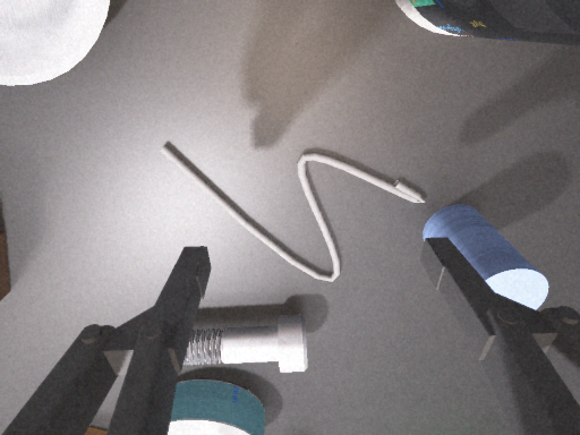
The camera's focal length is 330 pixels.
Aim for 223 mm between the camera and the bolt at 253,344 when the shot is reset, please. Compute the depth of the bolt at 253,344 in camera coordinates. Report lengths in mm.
around 181 mm
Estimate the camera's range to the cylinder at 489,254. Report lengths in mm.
around 129 mm
